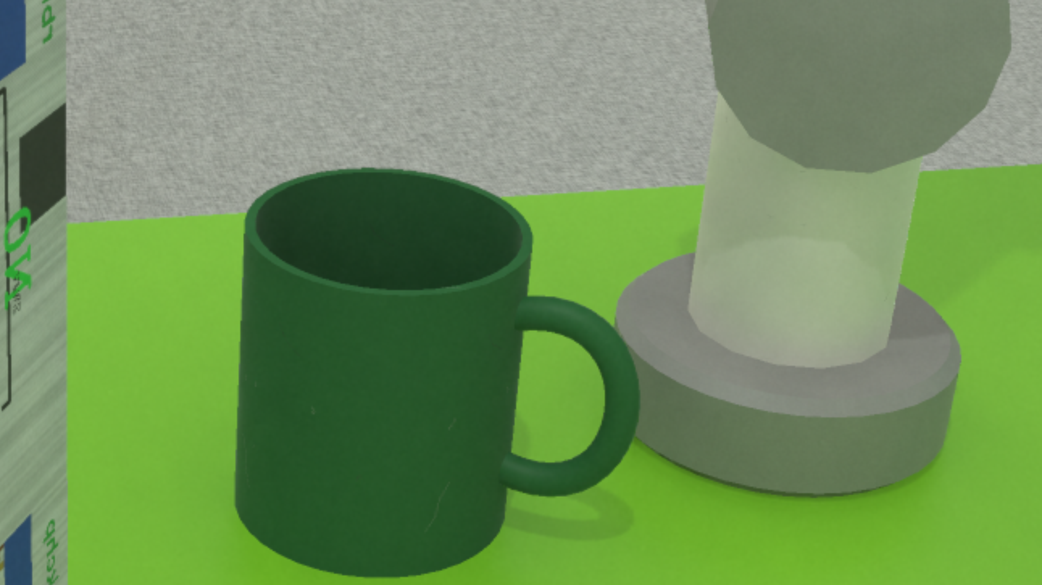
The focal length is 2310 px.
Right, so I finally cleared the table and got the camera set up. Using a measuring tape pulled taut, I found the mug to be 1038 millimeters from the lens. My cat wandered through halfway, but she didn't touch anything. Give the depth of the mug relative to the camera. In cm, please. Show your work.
Distance from the camera = 103.8 cm (your figure)
Answer: 103.8 cm
